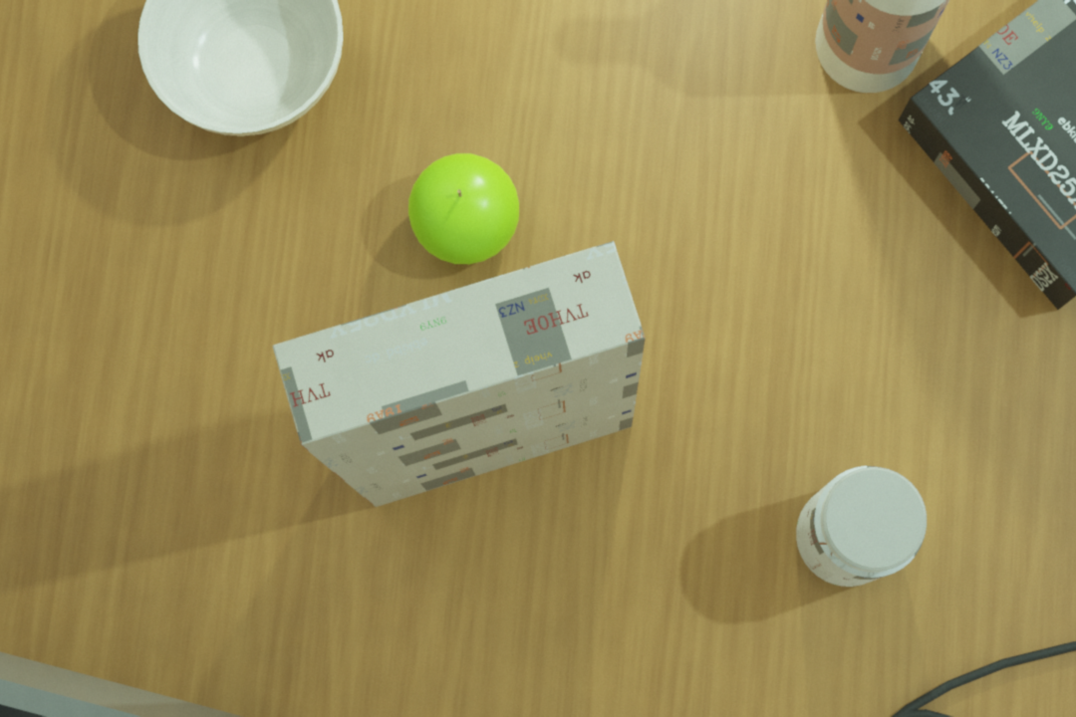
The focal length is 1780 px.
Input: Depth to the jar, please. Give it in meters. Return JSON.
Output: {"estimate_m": 1.094}
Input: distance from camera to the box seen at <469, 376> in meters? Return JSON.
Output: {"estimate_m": 0.914}
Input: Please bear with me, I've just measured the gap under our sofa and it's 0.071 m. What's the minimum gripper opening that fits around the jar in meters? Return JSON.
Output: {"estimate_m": 0.068}
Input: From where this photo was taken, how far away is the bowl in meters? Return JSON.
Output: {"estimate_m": 1.277}
